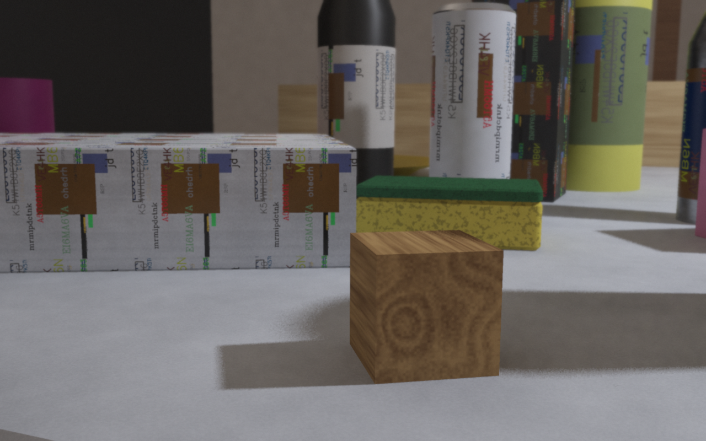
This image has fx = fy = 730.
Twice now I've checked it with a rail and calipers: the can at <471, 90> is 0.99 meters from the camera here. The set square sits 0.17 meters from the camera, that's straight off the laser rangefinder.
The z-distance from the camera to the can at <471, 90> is 0.99 meters.
